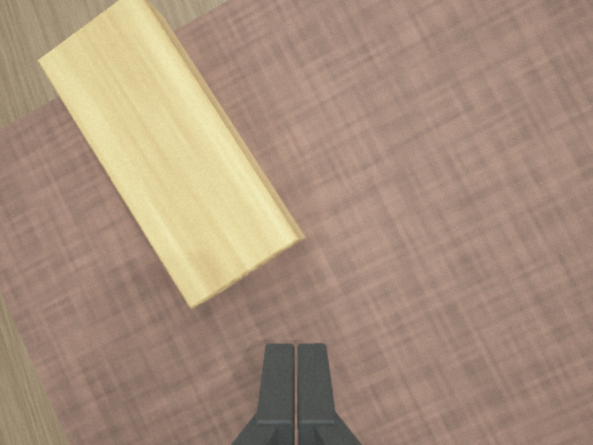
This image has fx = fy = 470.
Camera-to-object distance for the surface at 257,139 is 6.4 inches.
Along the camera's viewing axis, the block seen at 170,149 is 5.6 inches out.
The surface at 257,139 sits 6.4 inches from the camera.
